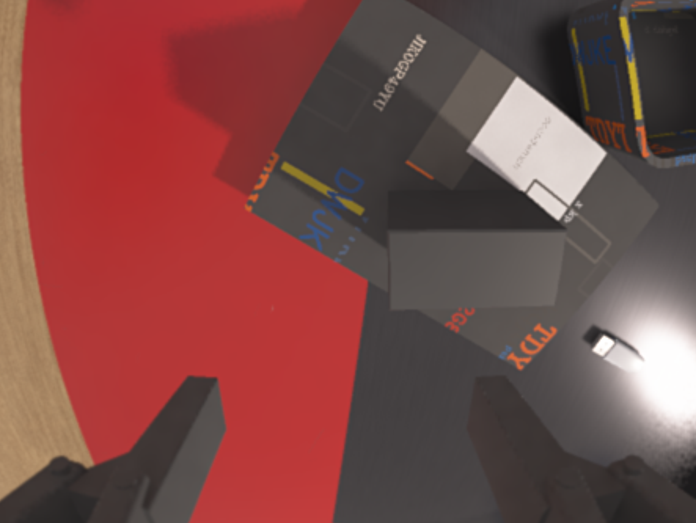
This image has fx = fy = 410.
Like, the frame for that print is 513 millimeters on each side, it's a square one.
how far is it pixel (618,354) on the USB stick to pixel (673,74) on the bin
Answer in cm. 17.2 centimeters
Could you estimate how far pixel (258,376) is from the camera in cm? 26.1 centimeters
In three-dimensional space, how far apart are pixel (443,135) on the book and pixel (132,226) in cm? 18.5 centimeters
